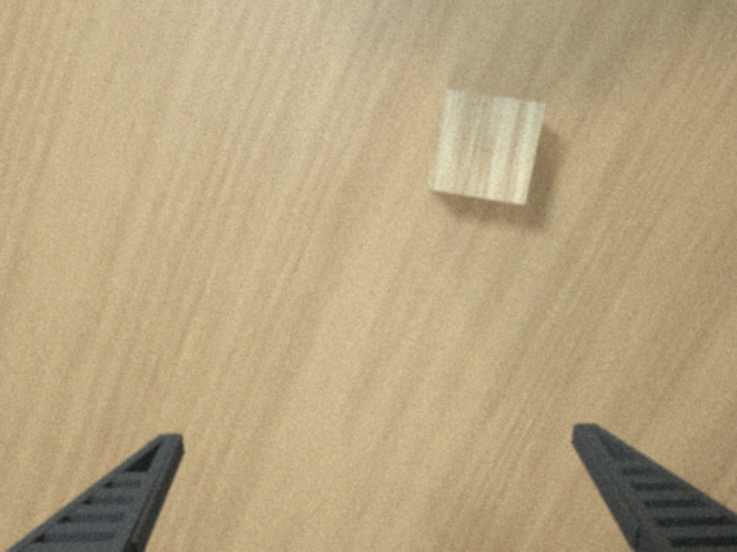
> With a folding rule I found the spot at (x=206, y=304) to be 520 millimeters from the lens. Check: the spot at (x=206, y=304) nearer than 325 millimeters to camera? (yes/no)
no
